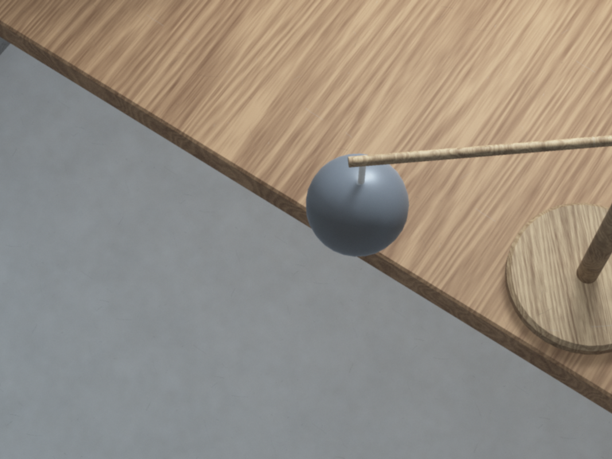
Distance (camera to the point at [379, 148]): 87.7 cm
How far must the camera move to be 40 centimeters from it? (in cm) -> 47.7
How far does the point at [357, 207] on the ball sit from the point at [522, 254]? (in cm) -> 21.1
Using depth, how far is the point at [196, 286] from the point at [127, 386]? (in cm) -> 15.6
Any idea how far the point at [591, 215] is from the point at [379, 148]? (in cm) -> 15.2
